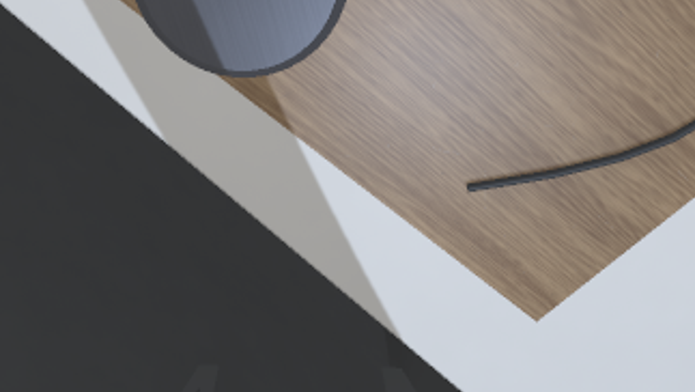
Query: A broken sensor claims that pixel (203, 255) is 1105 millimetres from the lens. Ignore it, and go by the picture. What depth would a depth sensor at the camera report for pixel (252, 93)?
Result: 367 millimetres
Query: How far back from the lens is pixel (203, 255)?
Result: 1001 millimetres
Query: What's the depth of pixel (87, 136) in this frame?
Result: 960 millimetres
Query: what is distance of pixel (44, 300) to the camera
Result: 711 millimetres
